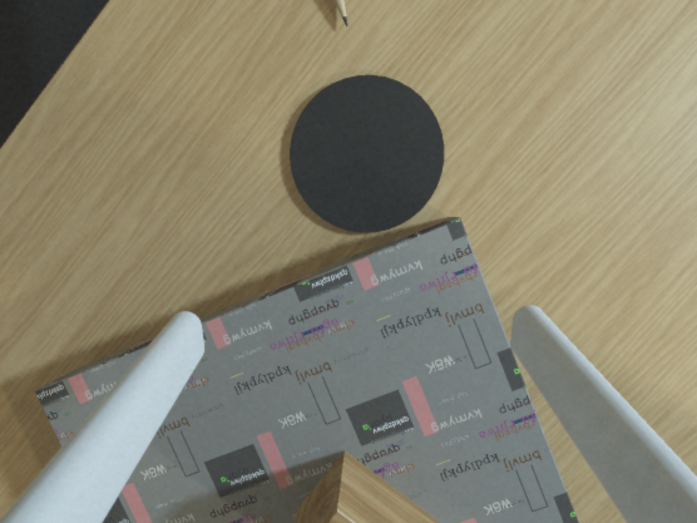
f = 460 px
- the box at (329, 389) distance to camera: 238 millimeters.
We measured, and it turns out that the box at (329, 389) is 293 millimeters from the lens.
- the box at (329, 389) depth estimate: 293 millimeters.
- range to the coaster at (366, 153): 321 millimeters.
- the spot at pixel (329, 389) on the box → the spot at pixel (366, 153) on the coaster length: 160 millimeters.
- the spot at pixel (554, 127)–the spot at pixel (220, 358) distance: 271 millimeters.
